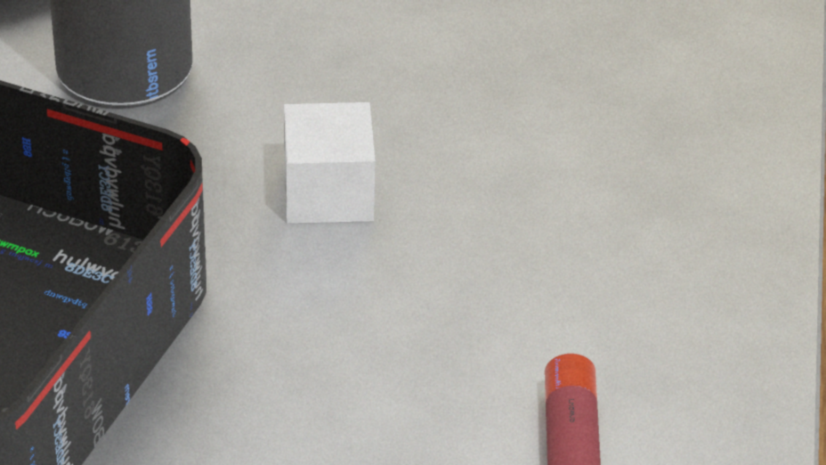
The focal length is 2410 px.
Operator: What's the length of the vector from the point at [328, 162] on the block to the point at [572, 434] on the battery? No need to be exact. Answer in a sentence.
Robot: They're about 18cm apart.
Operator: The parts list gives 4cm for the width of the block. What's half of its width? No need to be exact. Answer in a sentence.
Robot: That would be 2cm.
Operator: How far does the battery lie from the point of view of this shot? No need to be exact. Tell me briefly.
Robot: Depth: 97cm.
